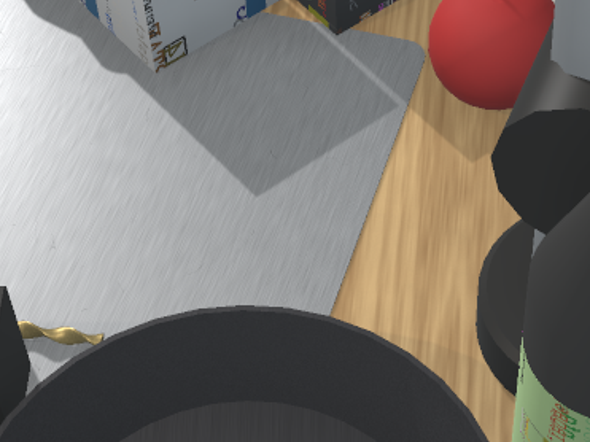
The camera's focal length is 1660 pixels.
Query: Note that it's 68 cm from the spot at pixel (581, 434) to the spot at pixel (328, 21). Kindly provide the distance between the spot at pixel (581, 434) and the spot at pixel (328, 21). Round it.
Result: 68 cm
